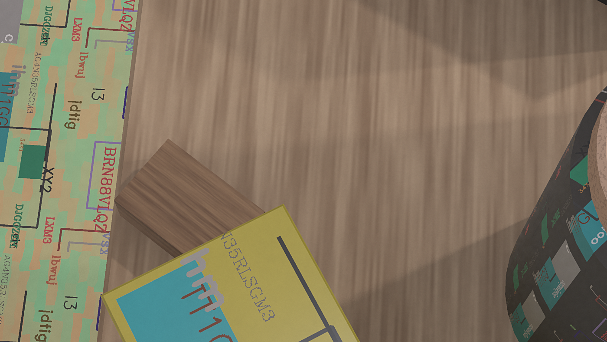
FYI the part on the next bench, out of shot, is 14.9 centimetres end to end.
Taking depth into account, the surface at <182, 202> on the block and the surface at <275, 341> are 8.8 centimetres apart.
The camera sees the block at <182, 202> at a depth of 45.4 centimetres.
